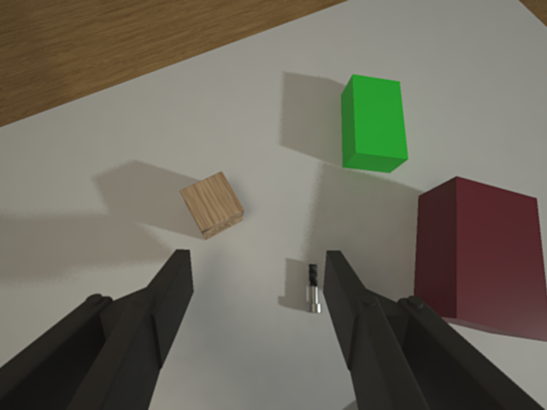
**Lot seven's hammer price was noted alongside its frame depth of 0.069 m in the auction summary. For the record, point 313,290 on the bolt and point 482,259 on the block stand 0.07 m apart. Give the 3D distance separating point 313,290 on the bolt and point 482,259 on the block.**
0.07 m

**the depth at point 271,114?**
0.153 m

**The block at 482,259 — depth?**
0.115 m

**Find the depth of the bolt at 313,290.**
0.121 m

